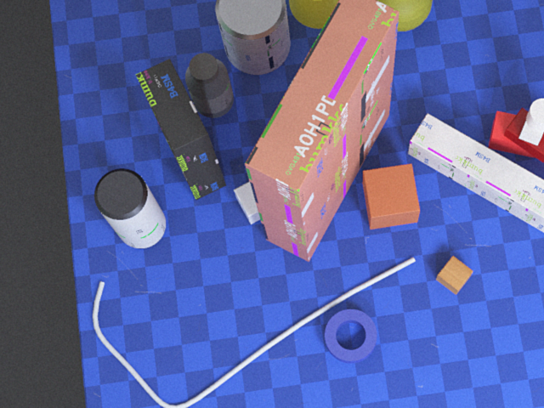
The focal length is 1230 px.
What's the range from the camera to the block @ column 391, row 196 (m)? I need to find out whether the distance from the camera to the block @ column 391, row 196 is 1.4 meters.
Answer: 1.297 meters
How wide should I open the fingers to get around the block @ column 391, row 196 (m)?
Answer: 0.054 meters
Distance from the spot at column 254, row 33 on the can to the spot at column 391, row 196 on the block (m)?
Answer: 0.223 meters
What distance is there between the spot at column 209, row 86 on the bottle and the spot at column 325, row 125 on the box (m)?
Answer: 0.265 meters
